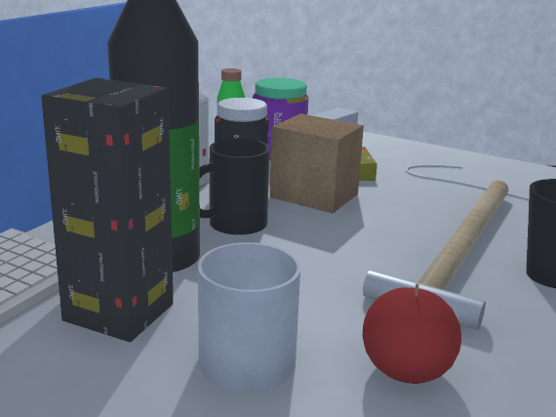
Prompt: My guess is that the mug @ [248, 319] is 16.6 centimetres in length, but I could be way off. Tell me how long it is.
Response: About 12.1 centimetres.

